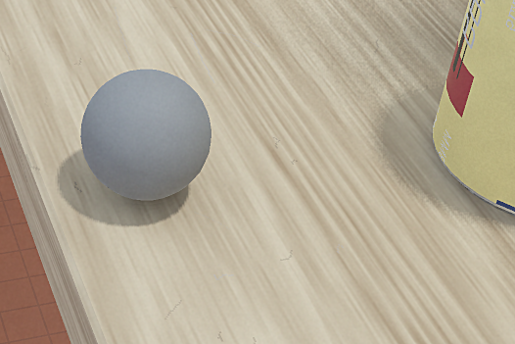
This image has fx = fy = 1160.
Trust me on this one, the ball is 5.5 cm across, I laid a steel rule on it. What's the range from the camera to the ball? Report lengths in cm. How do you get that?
Physical size ≈ 5.5 cm (from the question)
Endpoints: (99, 88), (191, 179)
Apparent size = √((191 - 99)² + (179 - 88)²) = 129 px
Distance = focal length × physical size / apparent size = 1160 × 5.5 / 129 = 49.5 cm
